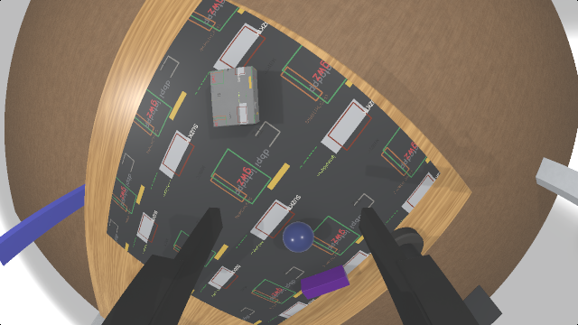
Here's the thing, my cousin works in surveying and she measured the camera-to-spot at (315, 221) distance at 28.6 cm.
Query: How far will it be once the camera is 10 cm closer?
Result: Going by the figure you gave, it's 18.6 cm.
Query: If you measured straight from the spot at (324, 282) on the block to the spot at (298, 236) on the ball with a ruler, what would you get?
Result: I get 11.8 cm.
